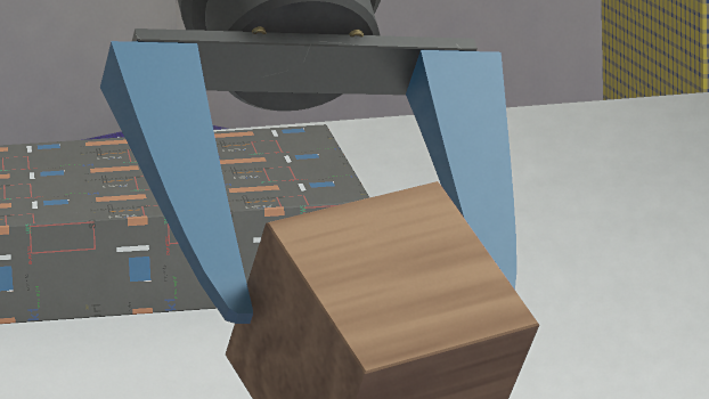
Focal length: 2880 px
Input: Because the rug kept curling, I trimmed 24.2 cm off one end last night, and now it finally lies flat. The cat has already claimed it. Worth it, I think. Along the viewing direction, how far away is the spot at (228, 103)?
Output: 631.3 cm
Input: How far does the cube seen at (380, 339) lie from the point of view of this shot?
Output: 84.7 cm
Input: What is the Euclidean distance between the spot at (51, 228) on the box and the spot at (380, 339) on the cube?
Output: 71.5 cm
